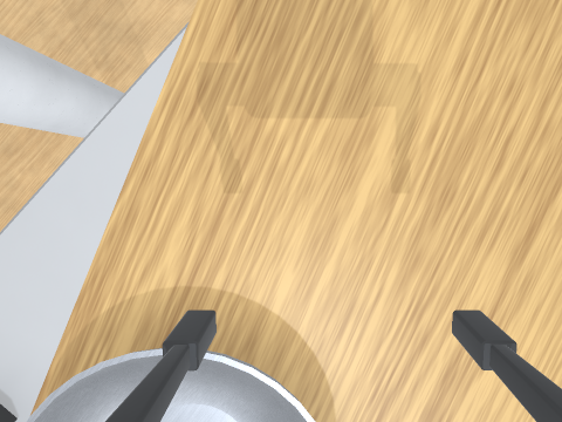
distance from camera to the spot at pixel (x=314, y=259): 9.7 inches
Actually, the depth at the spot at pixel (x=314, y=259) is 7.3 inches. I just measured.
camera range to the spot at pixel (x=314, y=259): 7.3 inches
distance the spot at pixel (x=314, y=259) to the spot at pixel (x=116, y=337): 3.6 inches
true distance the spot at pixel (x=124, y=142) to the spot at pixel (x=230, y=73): 2.1 inches
